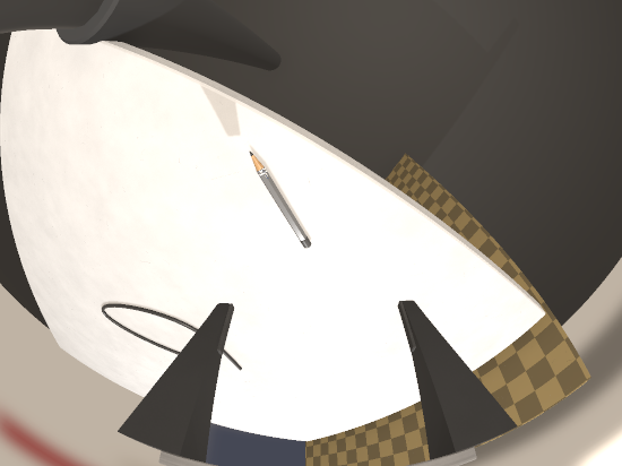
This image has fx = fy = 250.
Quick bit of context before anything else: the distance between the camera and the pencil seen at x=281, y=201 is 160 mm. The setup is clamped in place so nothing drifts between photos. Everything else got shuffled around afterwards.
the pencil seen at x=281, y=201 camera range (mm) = 160
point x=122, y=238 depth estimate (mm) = 185
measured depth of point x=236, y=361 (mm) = 291
